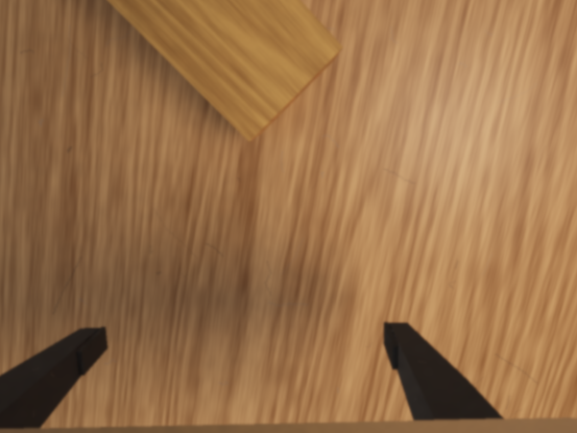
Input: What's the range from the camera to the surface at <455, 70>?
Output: 18.4 cm
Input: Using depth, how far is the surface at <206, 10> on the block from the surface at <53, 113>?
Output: 9.2 cm
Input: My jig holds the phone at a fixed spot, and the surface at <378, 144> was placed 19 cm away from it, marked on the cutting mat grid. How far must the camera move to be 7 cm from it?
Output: 12 cm
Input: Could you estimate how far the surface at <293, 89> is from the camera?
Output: 14.4 cm
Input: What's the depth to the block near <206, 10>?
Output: 13.9 cm
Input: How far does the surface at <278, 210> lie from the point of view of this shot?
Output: 19.8 cm
